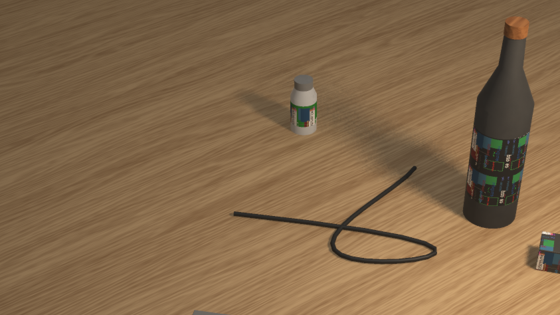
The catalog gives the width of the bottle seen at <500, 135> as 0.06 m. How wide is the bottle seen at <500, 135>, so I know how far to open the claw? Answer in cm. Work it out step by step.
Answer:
True size = 6.0 cm (as stated)
There's nothing to calculate: the width is 6.0 cm.
